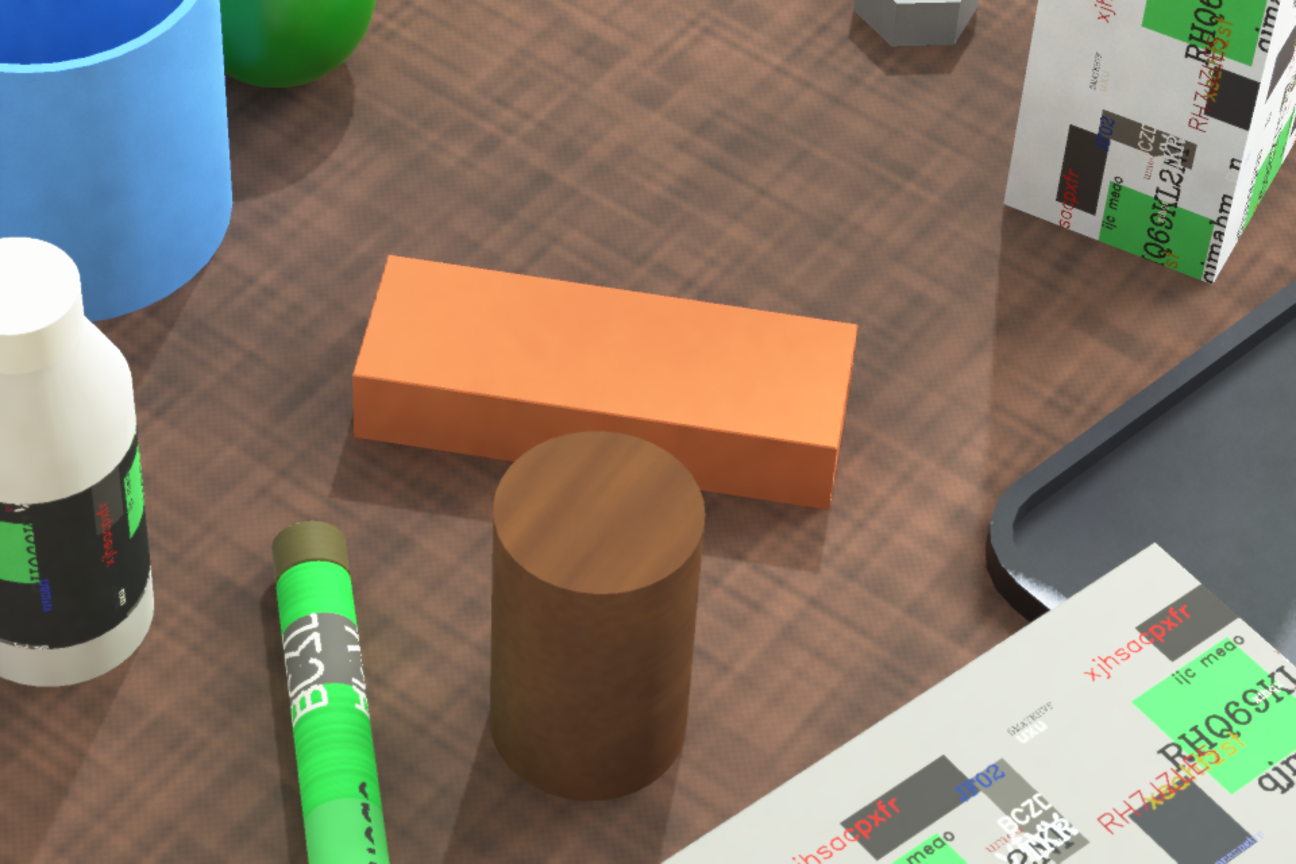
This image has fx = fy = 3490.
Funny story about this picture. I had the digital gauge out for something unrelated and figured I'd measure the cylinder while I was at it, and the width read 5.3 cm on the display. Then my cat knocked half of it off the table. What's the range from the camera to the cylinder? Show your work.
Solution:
True size = 5.3 cm (your figure)
Endpoints: (492, 613), (696, 617)
Apparent size = √((696 - 492)² + (617 - 613)²) = 204 px
Depth = focal length × true size / apparent size = 3490 × 5.3 / 204 = 90.7 cm
